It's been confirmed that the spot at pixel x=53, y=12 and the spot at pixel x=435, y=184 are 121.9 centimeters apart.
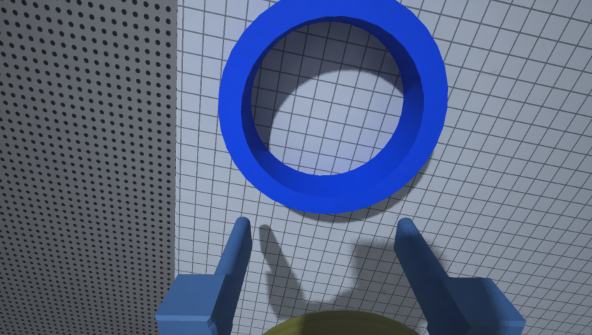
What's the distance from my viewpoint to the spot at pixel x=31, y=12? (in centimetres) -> The camera is 85.7 centimeters from the spot at pixel x=31, y=12.
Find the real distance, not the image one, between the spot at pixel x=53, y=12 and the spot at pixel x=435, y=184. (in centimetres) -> That's given as 121.9 centimeters.
